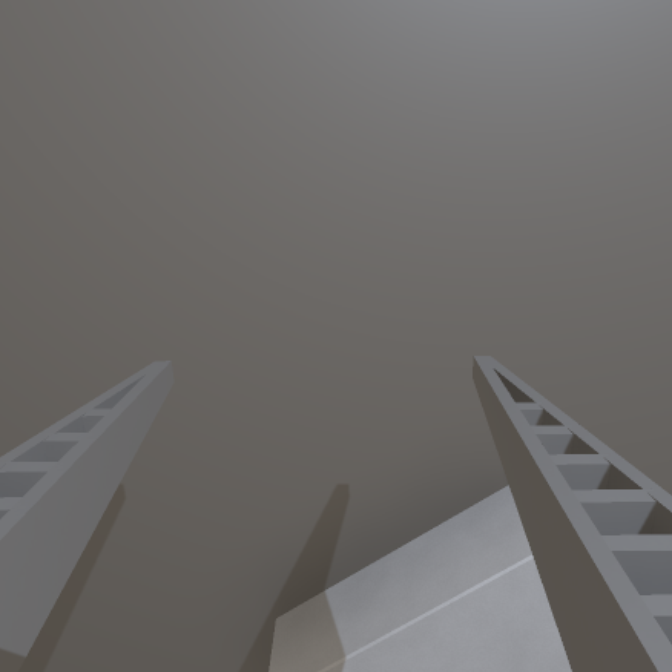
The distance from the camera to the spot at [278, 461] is 231 millimeters.
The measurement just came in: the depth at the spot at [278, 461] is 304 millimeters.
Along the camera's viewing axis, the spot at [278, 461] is 304 millimeters out.
